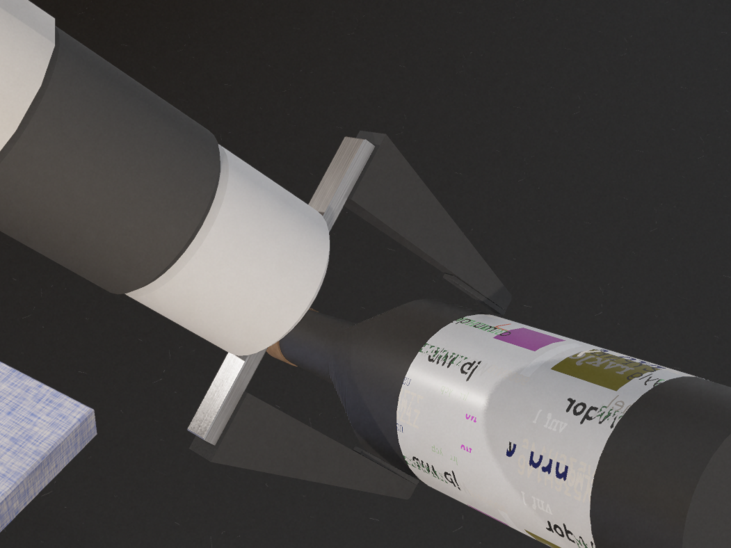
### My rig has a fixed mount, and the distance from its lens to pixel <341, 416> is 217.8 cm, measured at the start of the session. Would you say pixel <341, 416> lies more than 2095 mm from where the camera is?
Yes.

